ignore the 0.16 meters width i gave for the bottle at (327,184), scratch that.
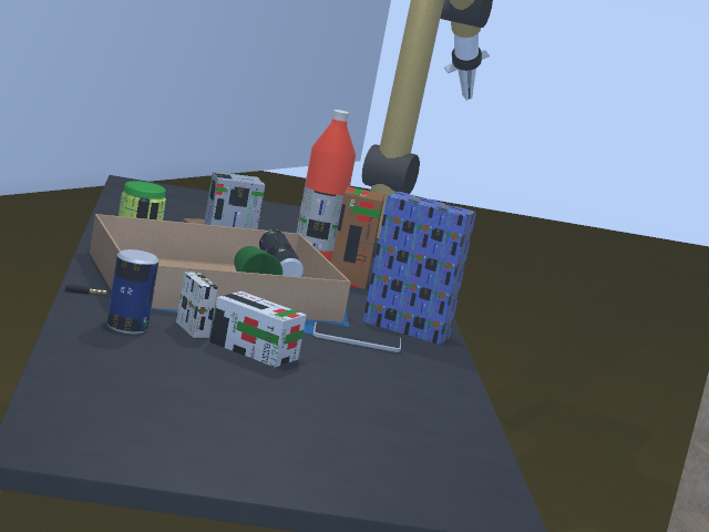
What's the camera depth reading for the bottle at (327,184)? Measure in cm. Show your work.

Actual size ≈ 7.8 cm
Endpoints: (306, 180), (345, 188)
Apparent size = √((345 − 306)² + (188 − 180)²) = 40 px
Focal length ≈ 1490 px
Distance = focal length × actual size ÷ apparent size = 1490 × 7.8 ÷ 40 = 290.6 cm
